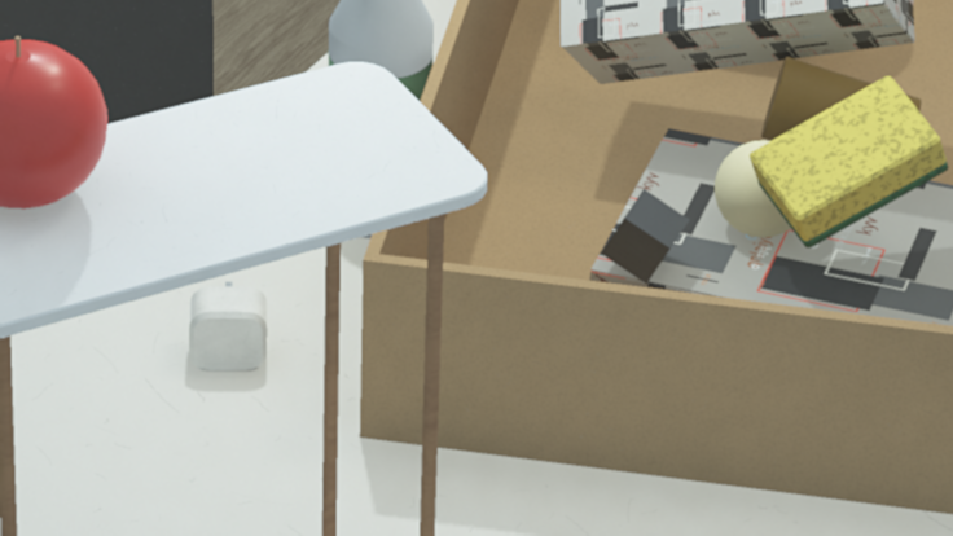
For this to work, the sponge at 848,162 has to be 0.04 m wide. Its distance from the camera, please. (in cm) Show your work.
Actual size ≈ 6.6 cm
Edge pixels: (822, 113), (876, 209)
Size in the image = √((876 − 822)² + (209 − 113)²) = 110 px
Focal length ≈ 4470 px
Distance from the camera = focal length × actual size / size in the image = 4470 × 6.6 / 110 = 268.2 cm
